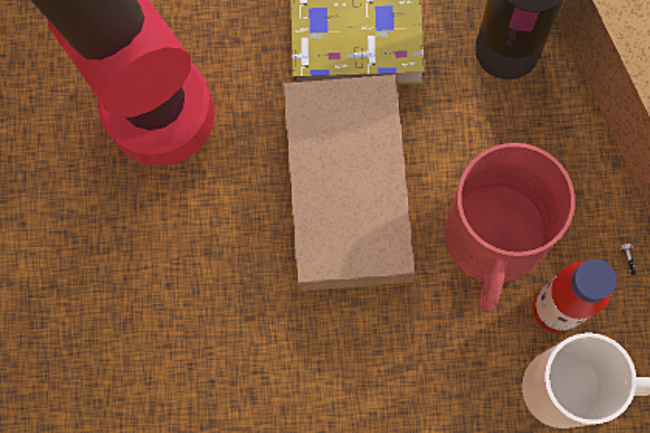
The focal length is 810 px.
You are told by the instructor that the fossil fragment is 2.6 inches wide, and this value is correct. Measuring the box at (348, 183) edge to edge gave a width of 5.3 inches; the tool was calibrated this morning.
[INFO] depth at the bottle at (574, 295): 32.3 inches
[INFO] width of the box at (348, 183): 5.3 inches
